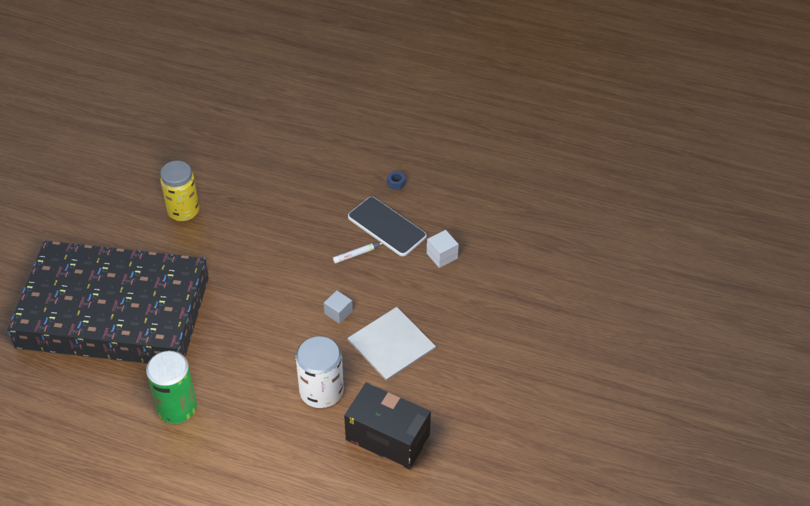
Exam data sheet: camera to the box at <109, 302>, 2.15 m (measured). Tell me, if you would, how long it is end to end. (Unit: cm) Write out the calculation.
Distance from the camera ≈ 215.0 cm (from the question)
Edges: (22, 293), (198, 313)
Apparent size = √((198 - 22)² + (313 - 293)²) = 177 px
Focal length ≈ 1250 px
Physical size = distance from the camera × apparent size / focal length = 215.0 × 177 / 1250 = 30.4 cm
